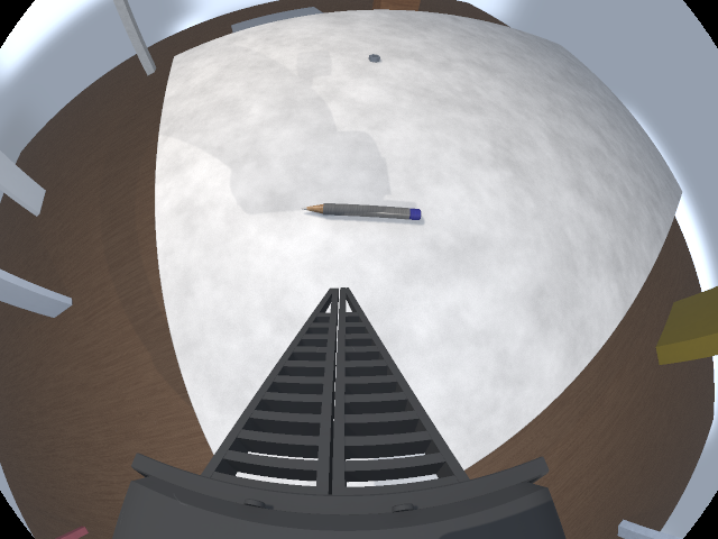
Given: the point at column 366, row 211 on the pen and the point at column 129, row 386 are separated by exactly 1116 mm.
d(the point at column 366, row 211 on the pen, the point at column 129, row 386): 1116 mm.
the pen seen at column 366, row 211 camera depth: 183 mm.
